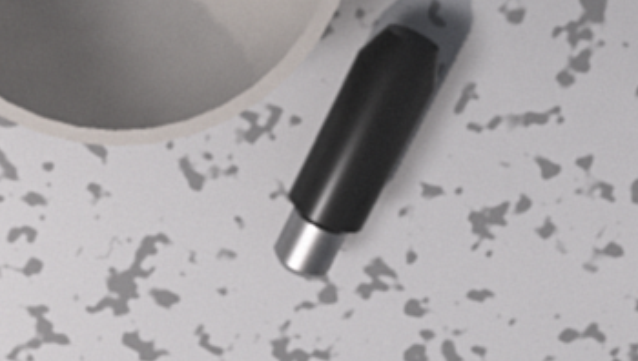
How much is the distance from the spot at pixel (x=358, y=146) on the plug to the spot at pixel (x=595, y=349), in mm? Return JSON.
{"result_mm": 83}
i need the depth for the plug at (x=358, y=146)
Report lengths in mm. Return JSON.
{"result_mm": 270}
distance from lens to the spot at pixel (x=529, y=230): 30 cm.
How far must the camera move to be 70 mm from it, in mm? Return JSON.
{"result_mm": 230}
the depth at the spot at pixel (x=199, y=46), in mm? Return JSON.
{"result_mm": 262}
